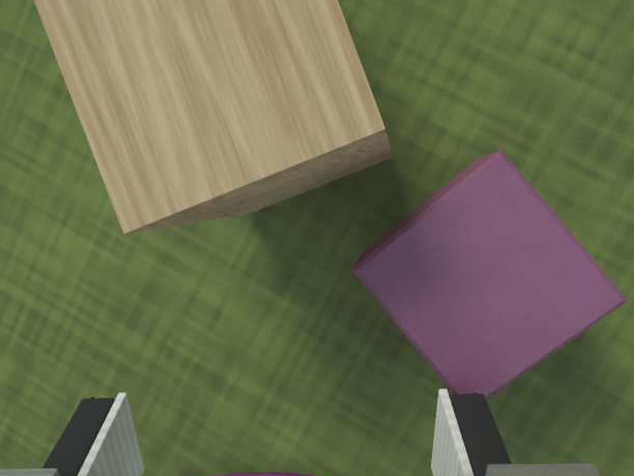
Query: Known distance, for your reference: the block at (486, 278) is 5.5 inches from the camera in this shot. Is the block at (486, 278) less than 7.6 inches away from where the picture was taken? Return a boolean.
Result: true
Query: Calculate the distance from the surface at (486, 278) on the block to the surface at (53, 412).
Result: 7.6 inches
